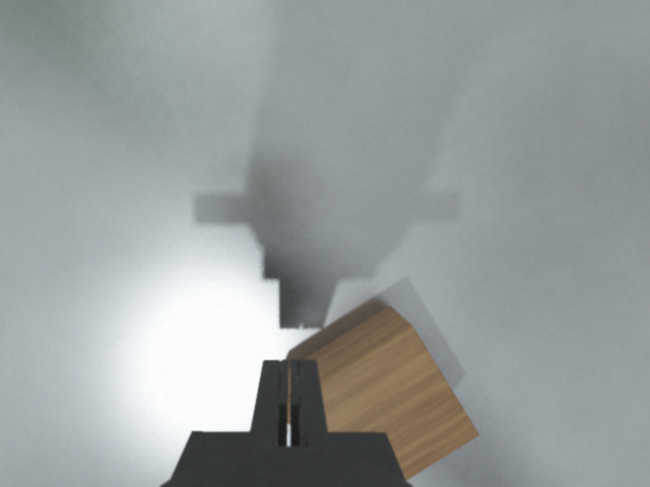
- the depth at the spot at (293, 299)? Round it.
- Looks like 8 inches.
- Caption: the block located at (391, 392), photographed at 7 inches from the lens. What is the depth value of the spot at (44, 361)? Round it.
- 8 inches.
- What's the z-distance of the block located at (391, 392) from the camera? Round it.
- I'll go with the given 7 inches.
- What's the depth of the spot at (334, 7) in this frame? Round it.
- The camera is 8 inches from the spot at (334, 7).
